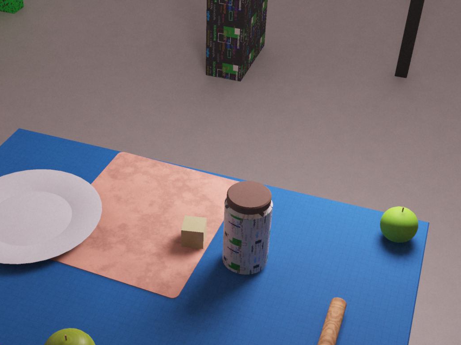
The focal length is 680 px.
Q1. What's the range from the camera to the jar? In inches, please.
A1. 41.3 inches or so.

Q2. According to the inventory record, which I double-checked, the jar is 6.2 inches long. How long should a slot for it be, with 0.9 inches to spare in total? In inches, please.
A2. That comes to 7.1 inches.

